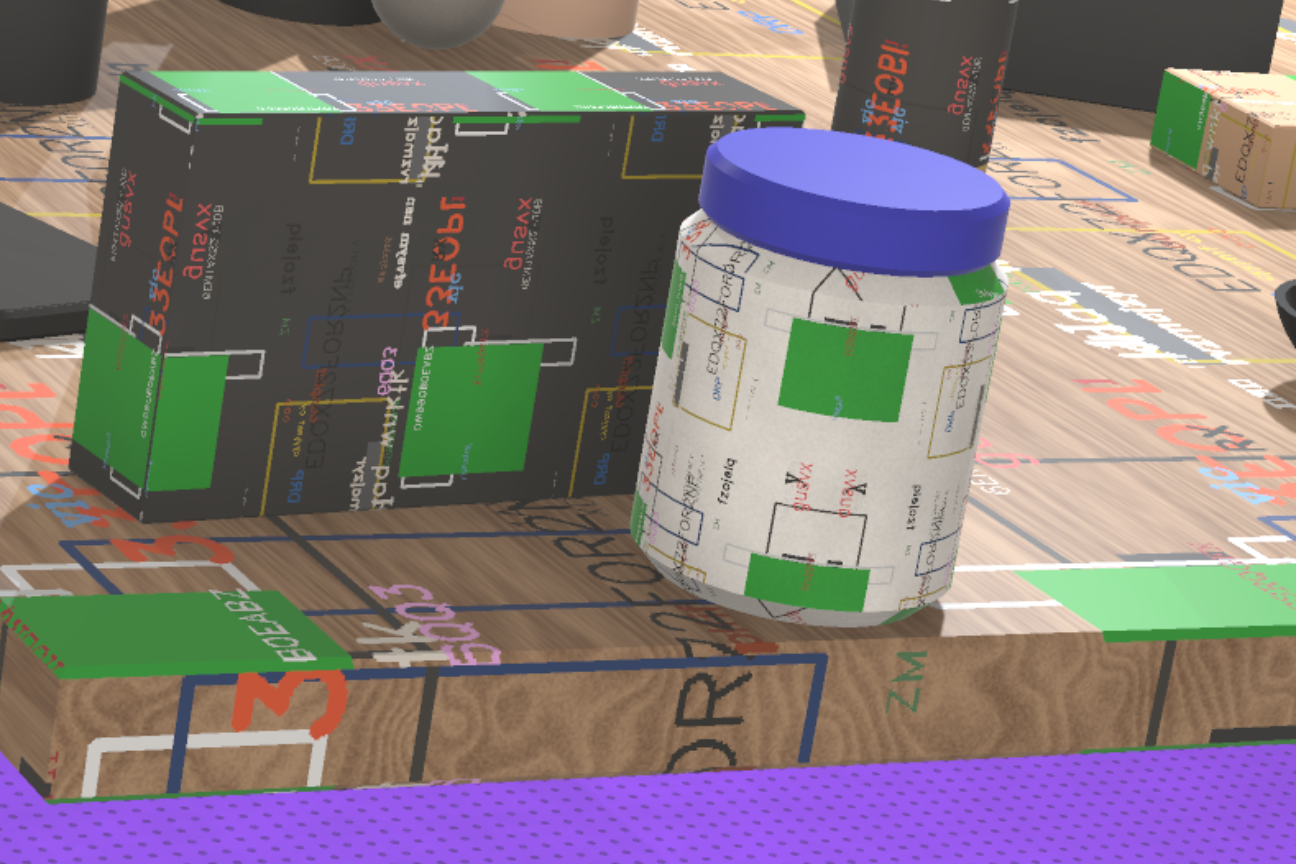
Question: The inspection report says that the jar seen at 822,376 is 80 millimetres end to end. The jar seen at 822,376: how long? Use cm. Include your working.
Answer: True size ≈ 8.0 cm (given)
No estimate is needed, so the answer is 8.0 cm.
